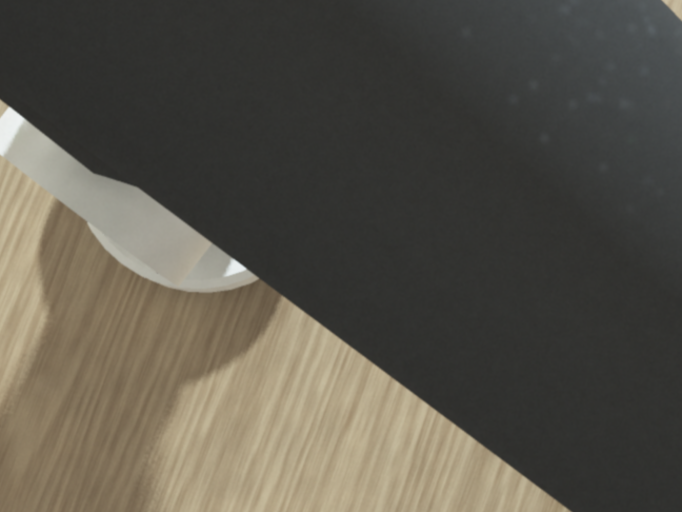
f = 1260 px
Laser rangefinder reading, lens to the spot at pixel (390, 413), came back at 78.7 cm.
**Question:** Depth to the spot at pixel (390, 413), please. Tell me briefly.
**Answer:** Depth: 78.7 cm.

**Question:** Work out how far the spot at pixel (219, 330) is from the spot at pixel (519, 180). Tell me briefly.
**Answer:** It comes to 60.3 cm.

